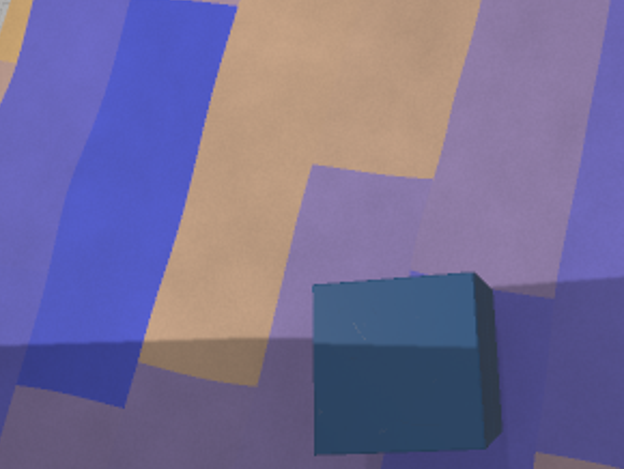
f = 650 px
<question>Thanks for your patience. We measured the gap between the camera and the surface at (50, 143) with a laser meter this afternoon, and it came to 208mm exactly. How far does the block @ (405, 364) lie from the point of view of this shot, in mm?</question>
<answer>Approximately 123mm</answer>
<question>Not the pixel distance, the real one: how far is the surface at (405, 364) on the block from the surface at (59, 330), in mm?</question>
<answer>Approximately 110mm</answer>
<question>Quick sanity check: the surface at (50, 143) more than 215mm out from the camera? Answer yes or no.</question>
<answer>No</answer>
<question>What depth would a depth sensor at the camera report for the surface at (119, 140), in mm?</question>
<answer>Approximately 199mm</answer>
